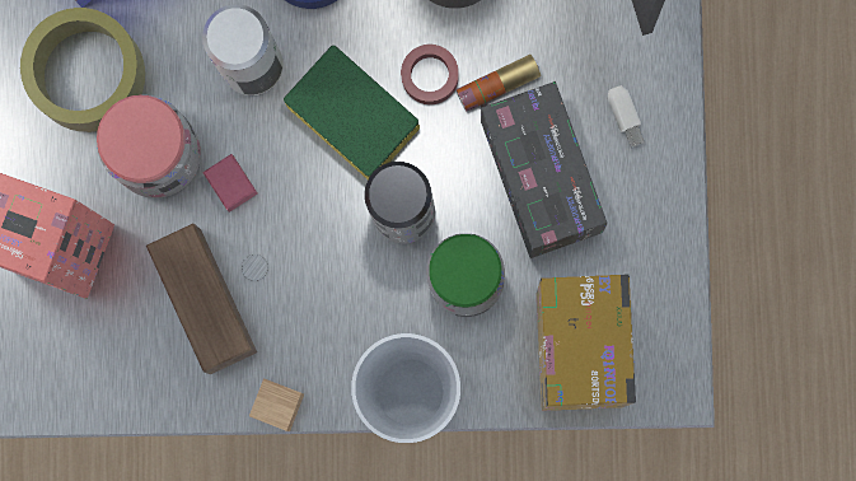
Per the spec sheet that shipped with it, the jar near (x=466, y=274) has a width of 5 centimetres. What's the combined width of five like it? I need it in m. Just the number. 0.25
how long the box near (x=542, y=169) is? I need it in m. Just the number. 0.1
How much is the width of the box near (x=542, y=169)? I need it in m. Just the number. 0.05
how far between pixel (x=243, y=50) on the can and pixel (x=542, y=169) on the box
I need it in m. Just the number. 0.21
